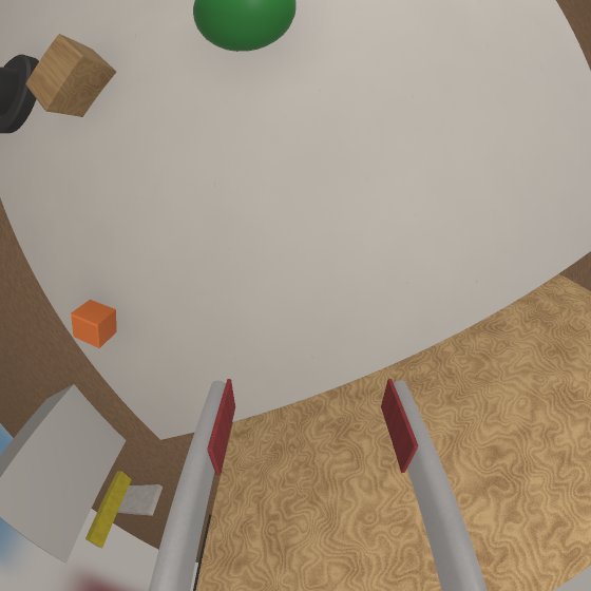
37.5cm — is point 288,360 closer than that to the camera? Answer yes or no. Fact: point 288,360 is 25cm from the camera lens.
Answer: yes
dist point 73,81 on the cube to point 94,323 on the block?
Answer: 20.1cm
